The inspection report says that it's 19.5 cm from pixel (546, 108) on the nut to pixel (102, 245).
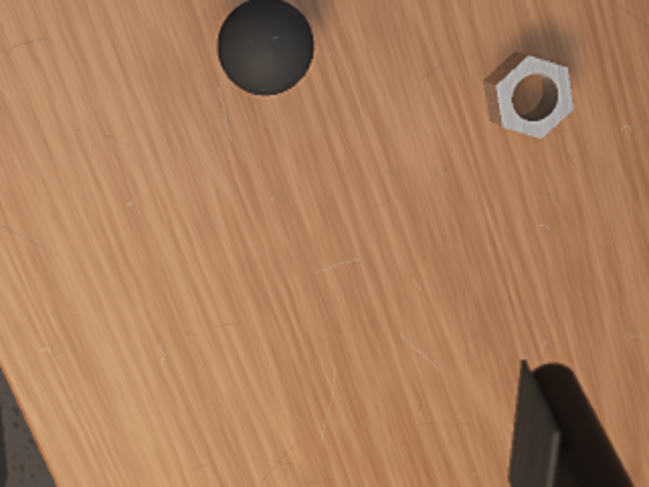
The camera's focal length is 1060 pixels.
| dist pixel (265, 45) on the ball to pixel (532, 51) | 12.4 cm |
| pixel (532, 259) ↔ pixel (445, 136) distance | 7.1 cm |
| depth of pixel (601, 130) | 46.8 cm |
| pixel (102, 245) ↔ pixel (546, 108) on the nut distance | 19.5 cm |
